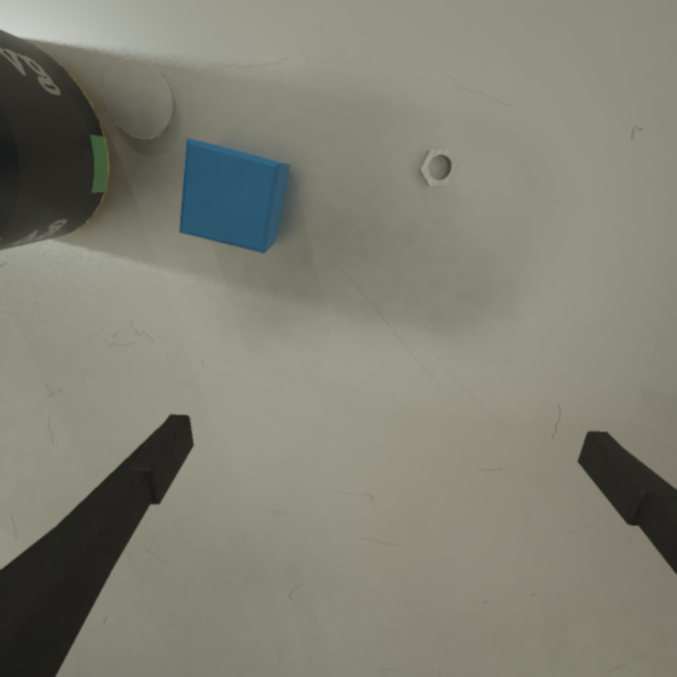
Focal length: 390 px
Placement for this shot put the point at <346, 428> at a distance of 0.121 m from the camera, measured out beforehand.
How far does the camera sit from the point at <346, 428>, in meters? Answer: 0.121
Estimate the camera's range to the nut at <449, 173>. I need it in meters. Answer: 0.089
